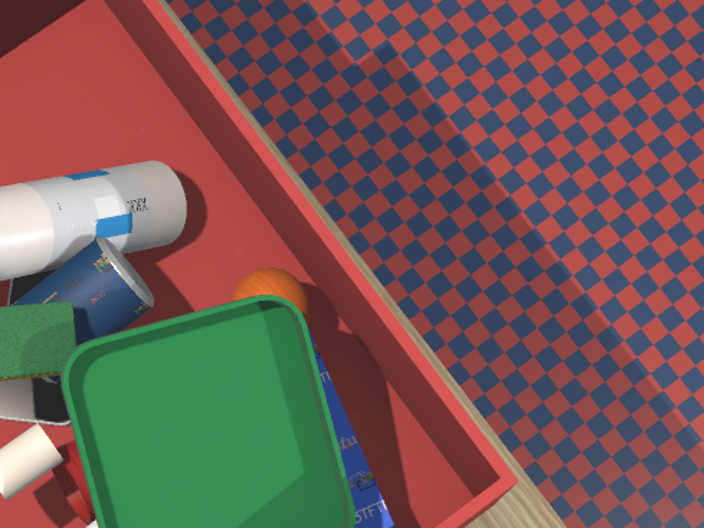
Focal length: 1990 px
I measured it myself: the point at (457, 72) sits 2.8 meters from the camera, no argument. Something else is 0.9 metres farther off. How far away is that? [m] 3.7
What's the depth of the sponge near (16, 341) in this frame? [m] 1.58
